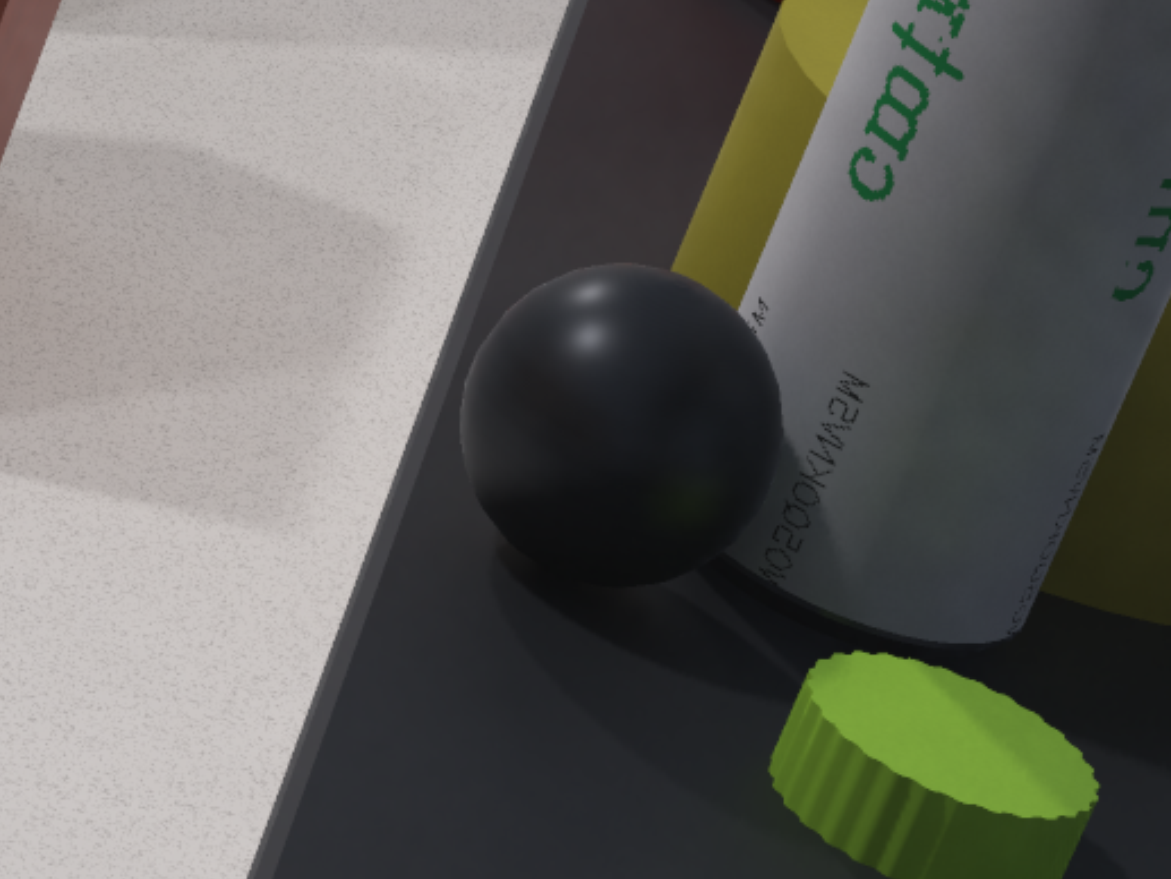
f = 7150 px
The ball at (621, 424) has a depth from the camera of 93 cm.
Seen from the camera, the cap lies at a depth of 90 cm.
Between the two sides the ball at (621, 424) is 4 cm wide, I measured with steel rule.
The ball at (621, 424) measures 4 cm across.
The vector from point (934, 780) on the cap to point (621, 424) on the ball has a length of 6 cm.
